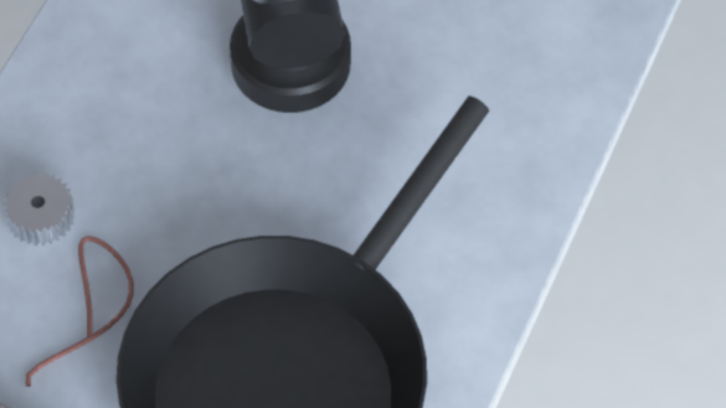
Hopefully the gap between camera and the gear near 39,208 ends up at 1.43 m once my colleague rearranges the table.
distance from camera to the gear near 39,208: 1.78 m.
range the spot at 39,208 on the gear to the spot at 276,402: 0.26 m.
